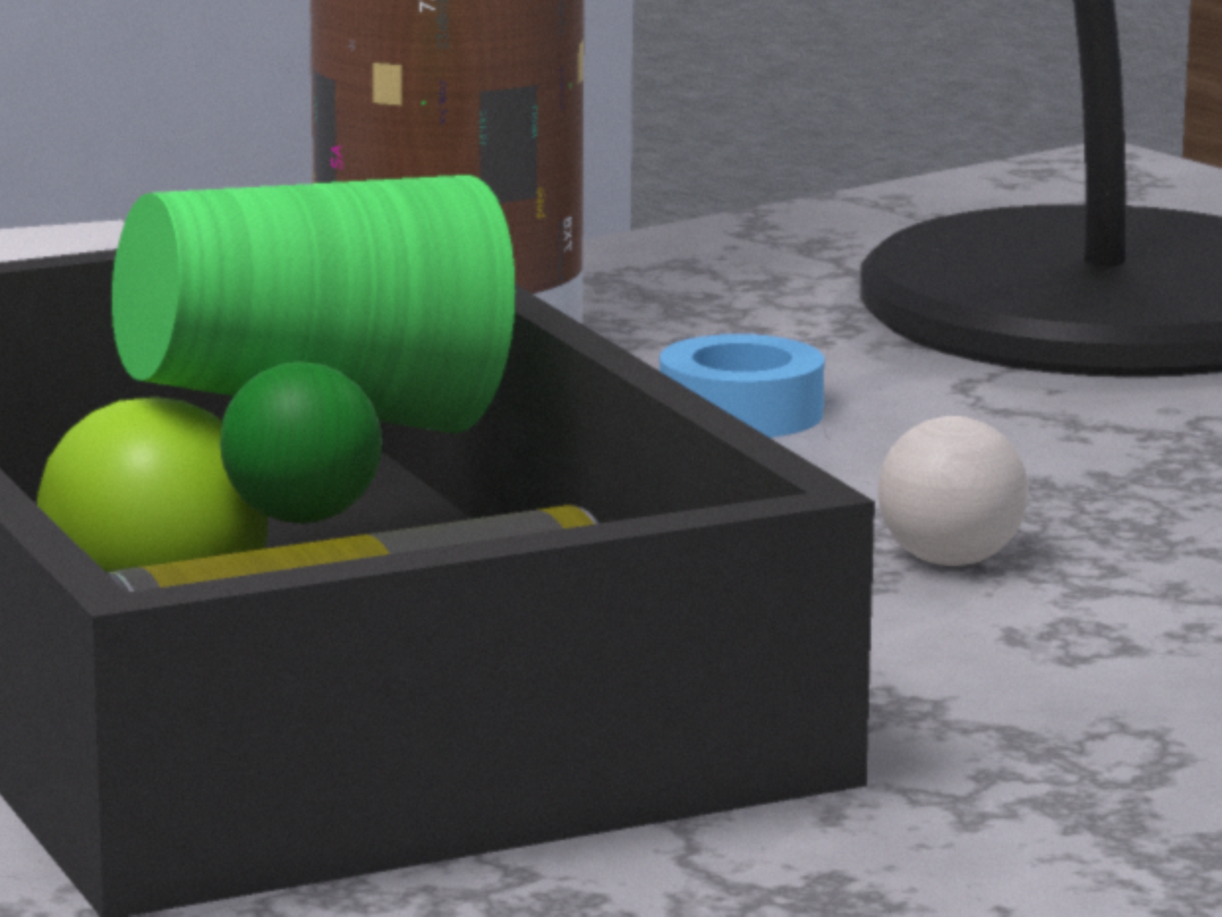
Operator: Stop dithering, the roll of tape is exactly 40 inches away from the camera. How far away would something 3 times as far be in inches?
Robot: 120
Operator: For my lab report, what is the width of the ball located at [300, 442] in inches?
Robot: 1.3
